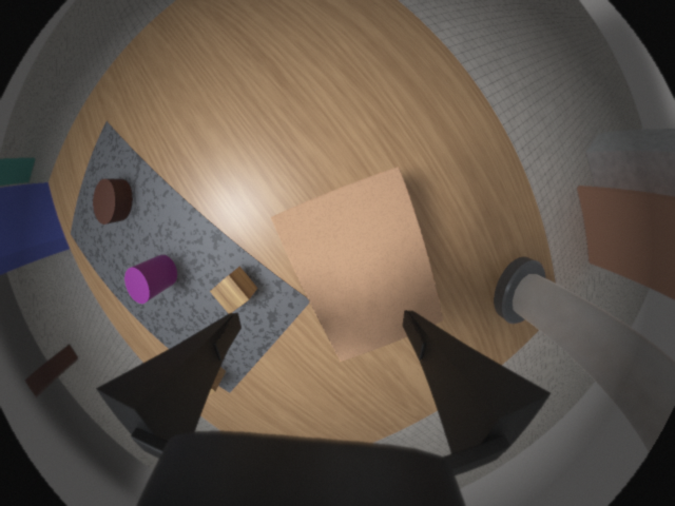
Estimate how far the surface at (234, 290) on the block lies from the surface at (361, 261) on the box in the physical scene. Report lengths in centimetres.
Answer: Roughly 12.2 cm
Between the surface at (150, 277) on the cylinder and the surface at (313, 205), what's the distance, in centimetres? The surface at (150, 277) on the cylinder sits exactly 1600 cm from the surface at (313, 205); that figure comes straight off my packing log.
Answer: Roughly 17.9 cm. The 1600 cm figure must have the wrong number or unit.
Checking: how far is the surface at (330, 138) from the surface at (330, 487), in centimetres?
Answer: Roughly 22.5 cm
